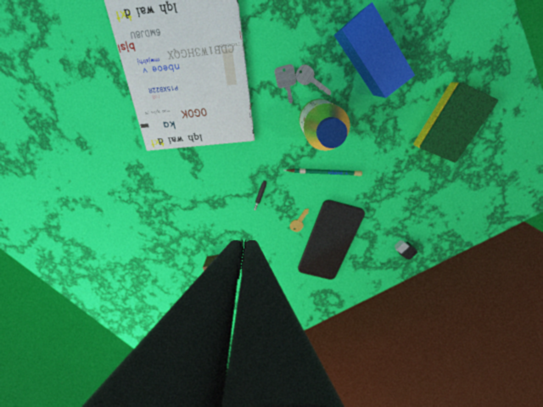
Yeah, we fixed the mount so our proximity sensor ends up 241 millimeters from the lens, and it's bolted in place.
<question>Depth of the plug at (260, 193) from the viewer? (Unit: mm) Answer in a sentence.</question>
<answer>Along the camera's viewing axis, the plug at (260, 193) is 425 millimeters out.</answer>
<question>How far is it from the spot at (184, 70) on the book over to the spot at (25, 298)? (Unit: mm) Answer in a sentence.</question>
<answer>The segment joining the spot at (184, 70) on the book and the spot at (25, 298) has a length of 1970 millimeters.</answer>
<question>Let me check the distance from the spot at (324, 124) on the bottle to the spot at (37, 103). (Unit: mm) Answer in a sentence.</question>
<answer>From the spot at (324, 124) on the bottle to the spot at (37, 103) it is 392 millimeters.</answer>
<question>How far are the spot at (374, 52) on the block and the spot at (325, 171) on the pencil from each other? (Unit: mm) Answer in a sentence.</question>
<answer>Taking depth into account, the spot at (374, 52) on the block and the spot at (325, 171) on the pencil are 161 millimeters apart.</answer>
